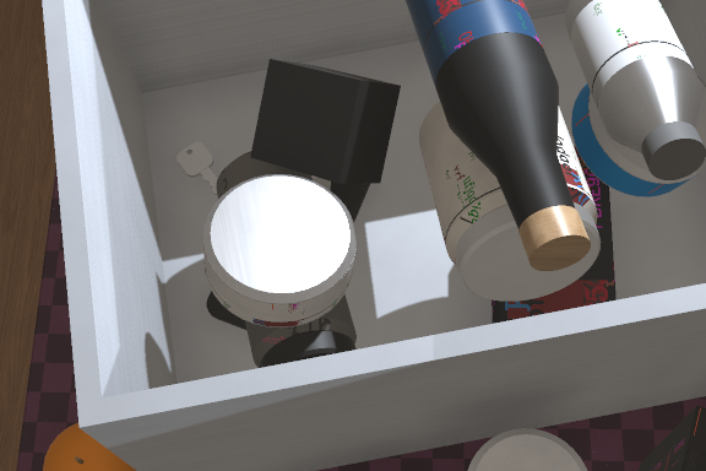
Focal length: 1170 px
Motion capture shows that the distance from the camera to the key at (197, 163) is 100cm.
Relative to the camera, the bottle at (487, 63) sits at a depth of 71cm.
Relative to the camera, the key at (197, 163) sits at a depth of 100cm.
